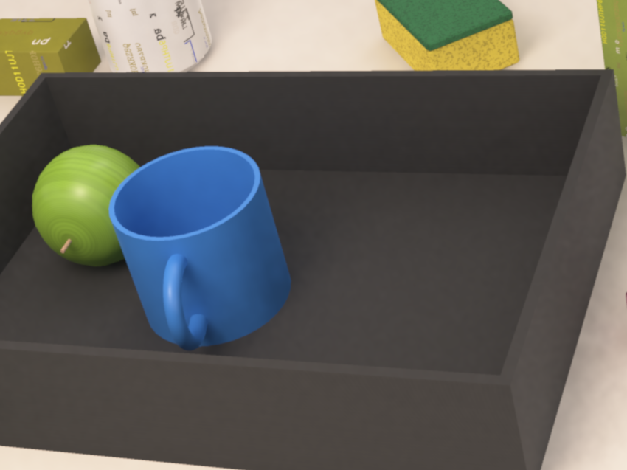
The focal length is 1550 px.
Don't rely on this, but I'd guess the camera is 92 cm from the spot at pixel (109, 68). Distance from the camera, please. 116.9 cm.
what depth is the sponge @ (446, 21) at 103.4 cm.
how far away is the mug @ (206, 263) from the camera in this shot 84.5 cm.
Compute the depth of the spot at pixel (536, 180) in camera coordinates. 93.5 cm.
